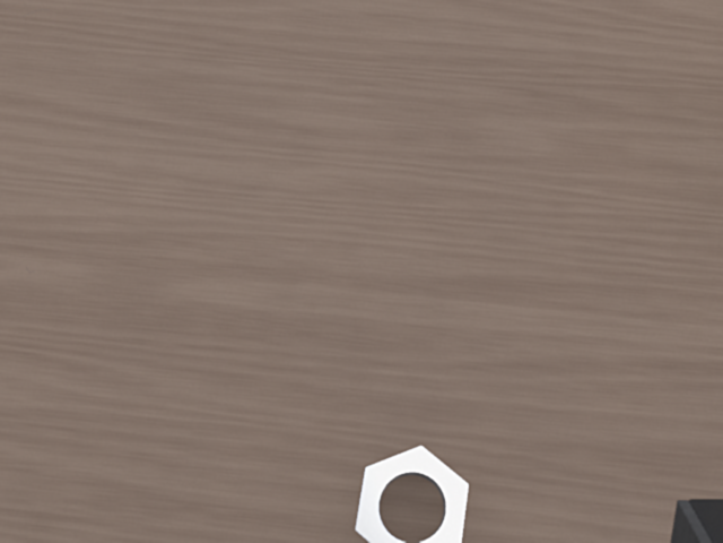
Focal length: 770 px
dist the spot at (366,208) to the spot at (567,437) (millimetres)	65
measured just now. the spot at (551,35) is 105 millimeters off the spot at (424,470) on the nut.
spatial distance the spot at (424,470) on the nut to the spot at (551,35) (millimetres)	105
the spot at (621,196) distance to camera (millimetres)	166
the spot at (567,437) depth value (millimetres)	150
